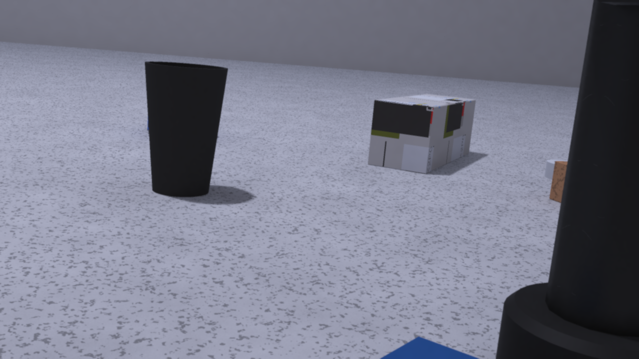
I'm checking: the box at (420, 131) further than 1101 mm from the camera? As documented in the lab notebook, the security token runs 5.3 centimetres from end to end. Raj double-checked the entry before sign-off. no
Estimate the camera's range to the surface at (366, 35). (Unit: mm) 3527
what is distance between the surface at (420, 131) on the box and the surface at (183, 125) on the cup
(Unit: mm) 316
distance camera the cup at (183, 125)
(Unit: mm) 566
